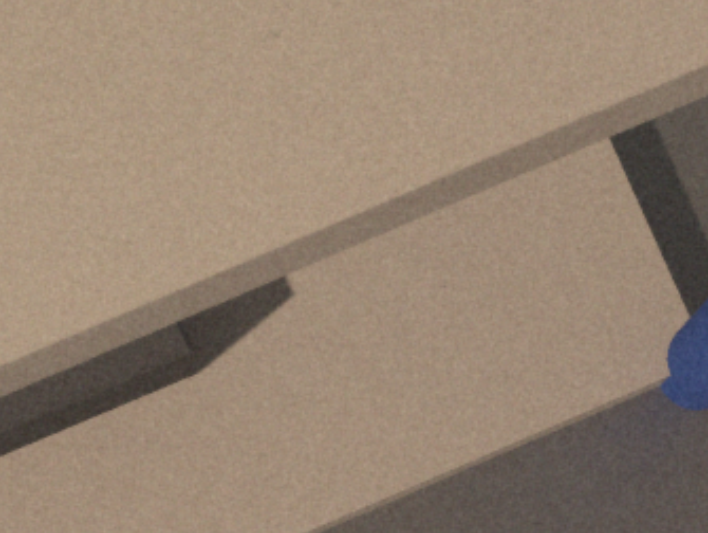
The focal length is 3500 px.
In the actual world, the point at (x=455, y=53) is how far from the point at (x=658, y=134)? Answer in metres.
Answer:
0.336
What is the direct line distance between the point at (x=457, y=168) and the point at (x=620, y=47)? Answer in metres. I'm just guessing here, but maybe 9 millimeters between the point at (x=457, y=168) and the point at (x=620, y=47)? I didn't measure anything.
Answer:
0.014
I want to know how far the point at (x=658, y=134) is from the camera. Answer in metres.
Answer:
0.575
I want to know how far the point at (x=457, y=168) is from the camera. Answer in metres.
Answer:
0.241
